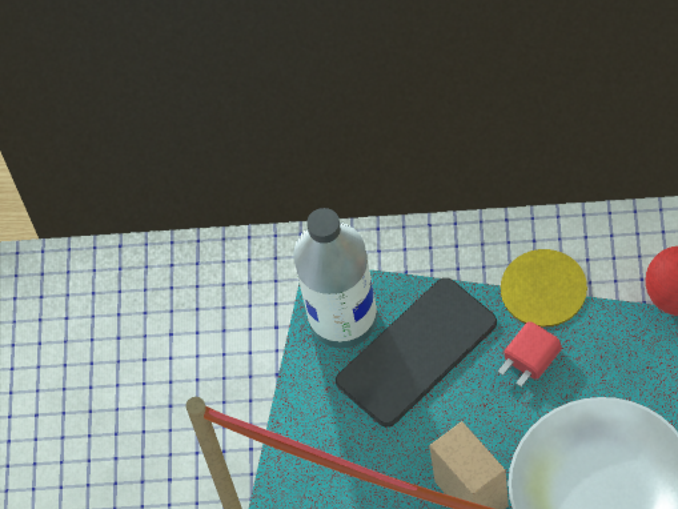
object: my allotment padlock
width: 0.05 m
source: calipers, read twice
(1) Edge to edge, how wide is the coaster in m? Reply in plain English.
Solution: Maybe 0.09 m.
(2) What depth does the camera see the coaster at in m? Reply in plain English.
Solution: 2.28 m or so.
